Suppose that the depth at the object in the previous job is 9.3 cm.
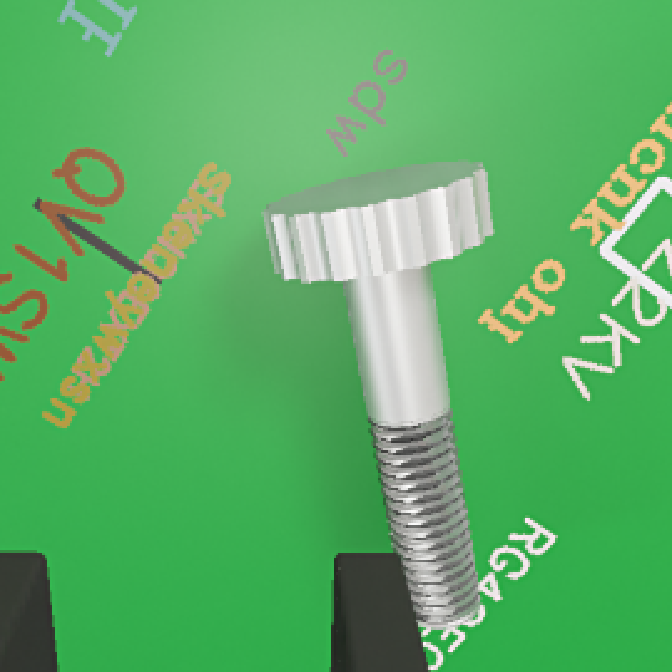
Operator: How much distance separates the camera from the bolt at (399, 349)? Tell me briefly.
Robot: It's roughly 20.3 cm from the lens.
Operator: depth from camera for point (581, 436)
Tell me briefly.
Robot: It's roughly 24.8 cm from the lens.
